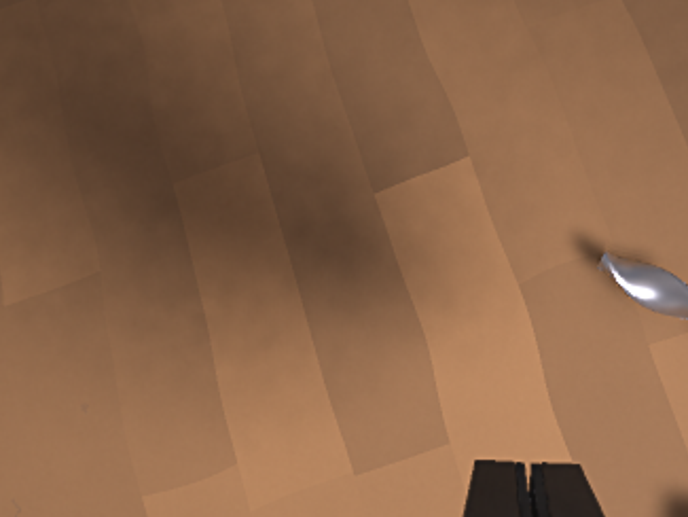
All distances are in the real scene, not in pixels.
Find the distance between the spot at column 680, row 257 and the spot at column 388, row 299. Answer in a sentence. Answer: I get 7 cm.
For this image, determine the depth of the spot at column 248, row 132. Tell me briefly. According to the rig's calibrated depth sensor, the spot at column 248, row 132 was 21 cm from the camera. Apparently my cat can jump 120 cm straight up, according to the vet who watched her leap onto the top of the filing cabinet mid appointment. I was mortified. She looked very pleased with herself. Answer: Depth: 21 cm.
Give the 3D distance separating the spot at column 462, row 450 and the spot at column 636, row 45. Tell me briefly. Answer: 12 cm
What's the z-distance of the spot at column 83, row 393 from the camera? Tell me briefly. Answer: 21 cm.
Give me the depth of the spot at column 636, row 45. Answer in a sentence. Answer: The depth is 19 cm.
